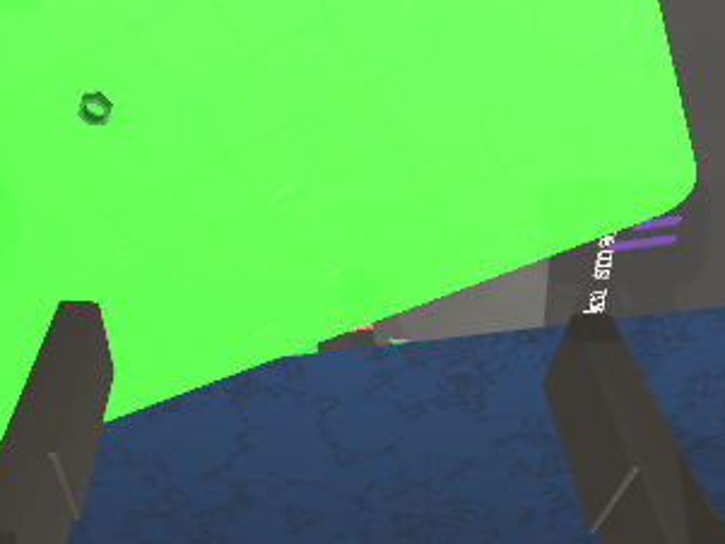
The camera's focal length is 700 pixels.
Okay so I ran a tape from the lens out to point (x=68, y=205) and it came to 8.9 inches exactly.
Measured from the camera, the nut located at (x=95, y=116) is 8 inches away.
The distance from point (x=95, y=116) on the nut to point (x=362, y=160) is 3.3 inches.
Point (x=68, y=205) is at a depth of 8.9 inches.
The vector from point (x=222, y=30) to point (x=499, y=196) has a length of 4.2 inches.
